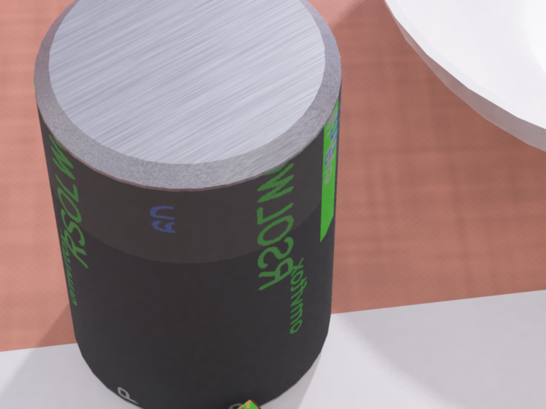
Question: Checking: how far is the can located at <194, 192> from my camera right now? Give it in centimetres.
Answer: 39.2 centimetres

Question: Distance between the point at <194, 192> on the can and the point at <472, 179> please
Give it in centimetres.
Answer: 15.9 centimetres

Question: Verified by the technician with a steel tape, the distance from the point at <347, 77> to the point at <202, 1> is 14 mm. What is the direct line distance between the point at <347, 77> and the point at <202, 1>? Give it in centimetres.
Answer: That 14 mm doesn't fit this picture. I'd estimate 14 centimetres.

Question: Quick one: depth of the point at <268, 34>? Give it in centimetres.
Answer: 41.5 centimetres

